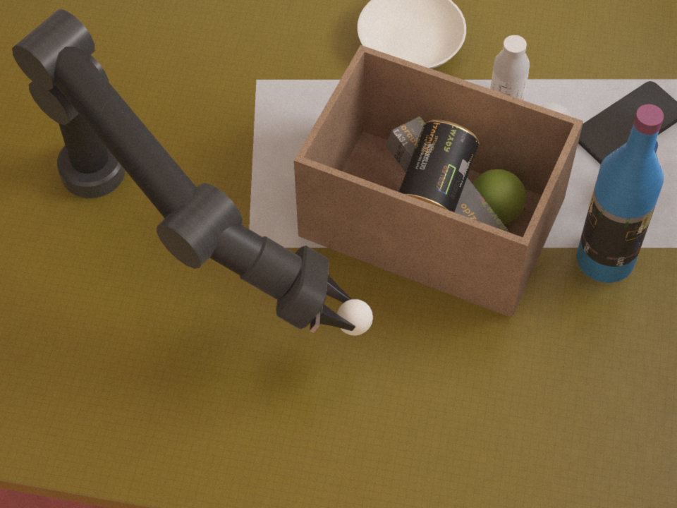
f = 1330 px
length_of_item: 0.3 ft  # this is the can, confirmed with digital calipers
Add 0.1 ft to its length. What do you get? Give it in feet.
0.4 ft.
